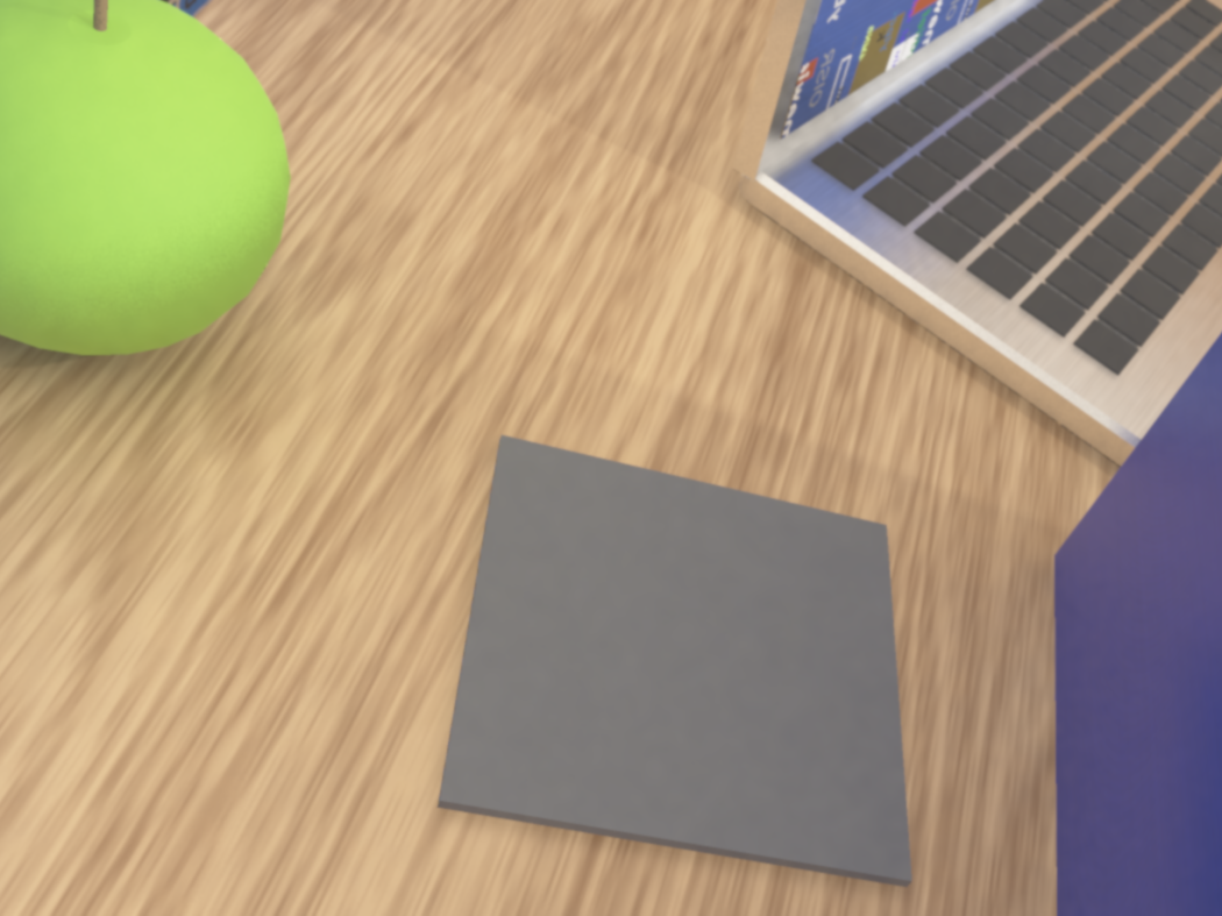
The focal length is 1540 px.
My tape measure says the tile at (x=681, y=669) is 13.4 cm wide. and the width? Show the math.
True size = 13.4 cm (given)
No estimate is needed, so the answer is 13.4 cm.
